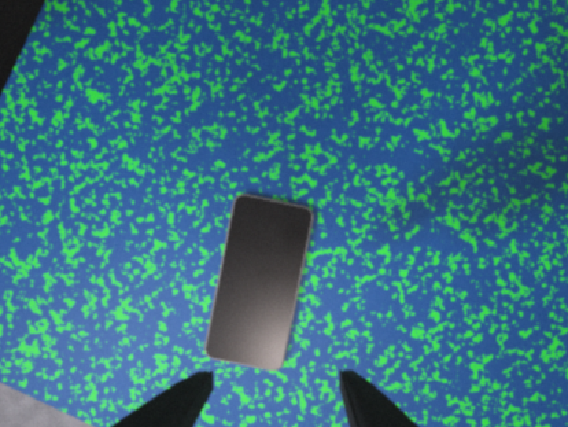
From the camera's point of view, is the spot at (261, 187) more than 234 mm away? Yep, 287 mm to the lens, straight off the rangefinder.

yes

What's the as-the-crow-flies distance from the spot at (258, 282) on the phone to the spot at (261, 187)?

85 mm

